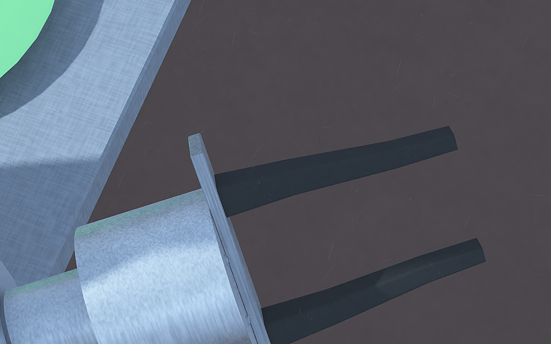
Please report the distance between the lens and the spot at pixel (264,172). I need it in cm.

57.7

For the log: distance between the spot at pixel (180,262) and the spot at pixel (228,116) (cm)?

128.9

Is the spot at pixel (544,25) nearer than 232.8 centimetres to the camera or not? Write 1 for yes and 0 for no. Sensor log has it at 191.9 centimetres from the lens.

1

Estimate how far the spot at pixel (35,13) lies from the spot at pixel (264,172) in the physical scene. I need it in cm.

28.9

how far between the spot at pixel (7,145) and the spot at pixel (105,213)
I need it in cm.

99.5

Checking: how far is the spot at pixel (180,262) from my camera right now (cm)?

56.1

